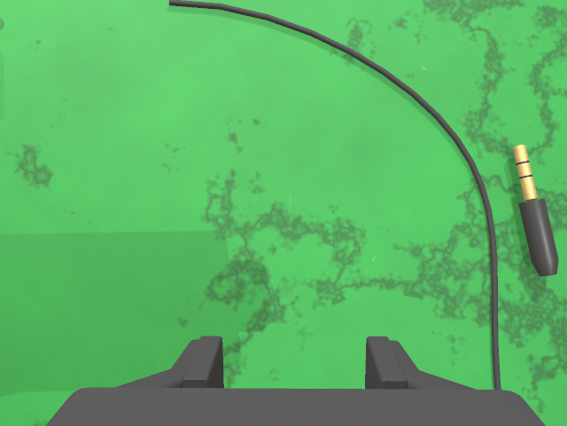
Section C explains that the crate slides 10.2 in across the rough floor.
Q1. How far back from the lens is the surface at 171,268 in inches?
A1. 9.5 in

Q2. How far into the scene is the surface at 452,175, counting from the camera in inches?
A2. 10 in

